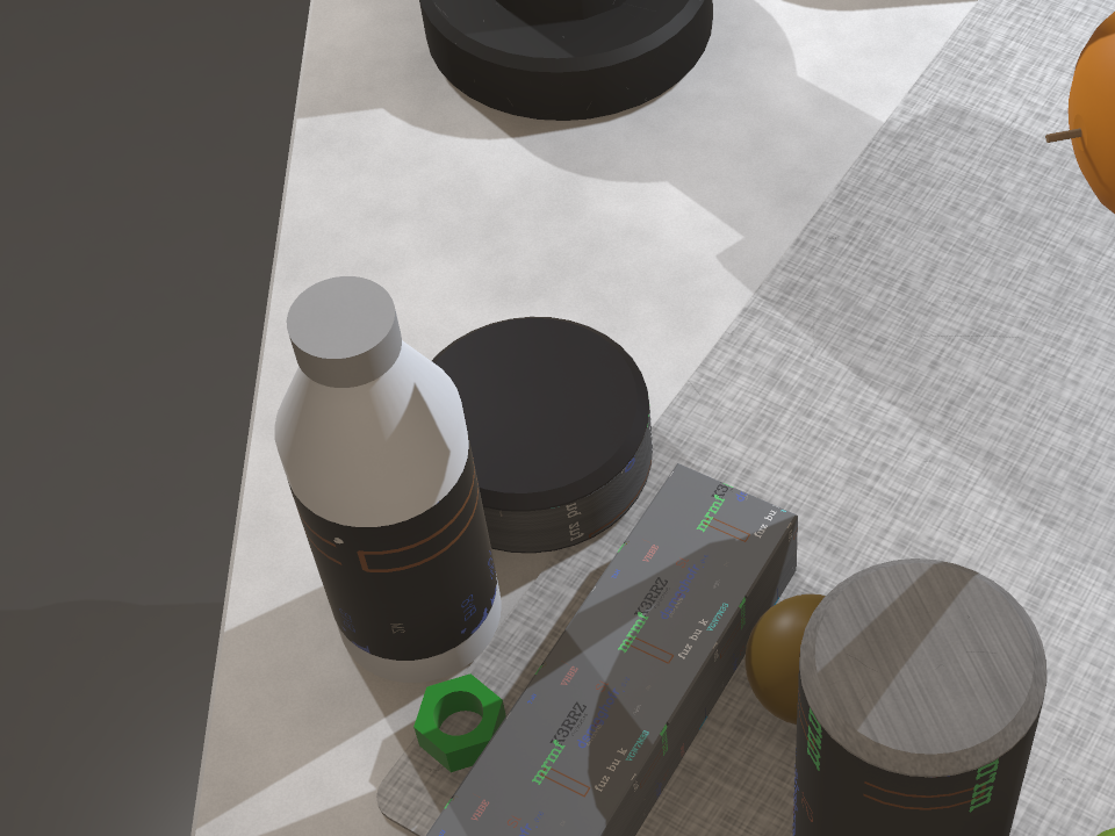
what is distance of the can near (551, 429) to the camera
661 mm
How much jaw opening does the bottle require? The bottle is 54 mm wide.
54 mm
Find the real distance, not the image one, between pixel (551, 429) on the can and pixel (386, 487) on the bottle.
116 mm
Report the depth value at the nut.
632 mm
